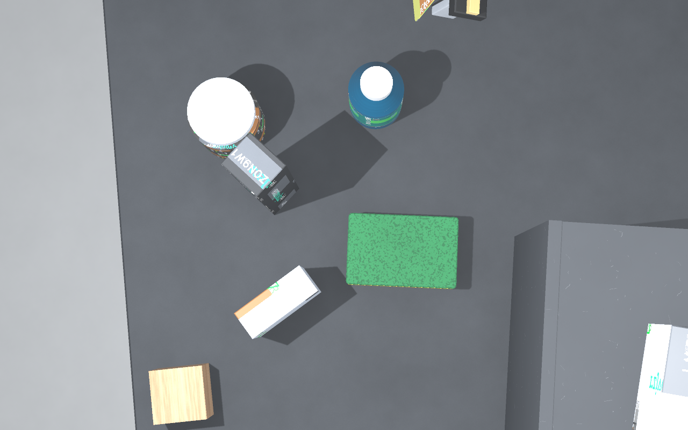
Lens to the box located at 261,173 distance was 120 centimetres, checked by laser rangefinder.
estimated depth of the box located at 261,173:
120 centimetres
